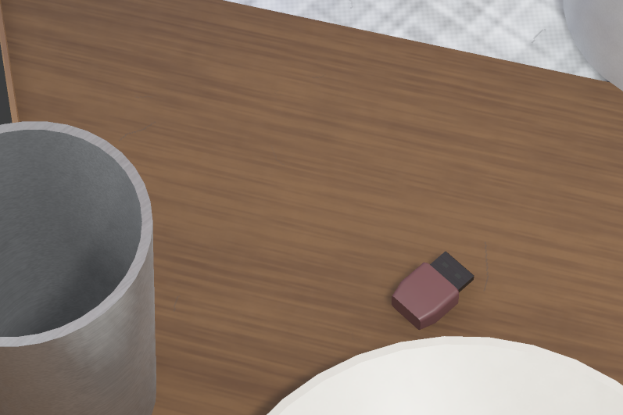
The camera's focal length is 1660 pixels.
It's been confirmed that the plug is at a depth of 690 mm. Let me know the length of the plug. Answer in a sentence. The overall length of the plug works out to 34 mm.
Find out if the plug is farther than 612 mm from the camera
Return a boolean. True
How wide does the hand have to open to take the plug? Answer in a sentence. Width-wise, the plug comes in at 22 mm.
